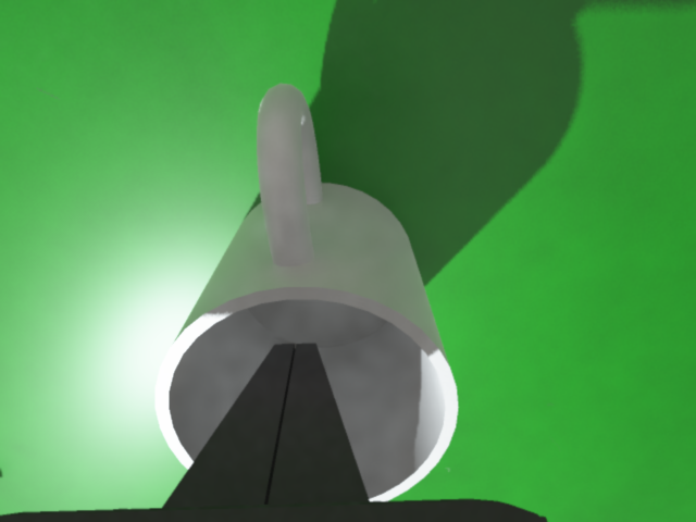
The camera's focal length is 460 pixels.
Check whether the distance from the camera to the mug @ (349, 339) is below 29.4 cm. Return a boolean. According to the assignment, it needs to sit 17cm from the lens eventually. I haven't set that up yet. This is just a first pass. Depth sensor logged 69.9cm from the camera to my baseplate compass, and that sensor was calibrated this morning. True
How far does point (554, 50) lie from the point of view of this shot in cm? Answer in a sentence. I'd estimate 14.5 cm.
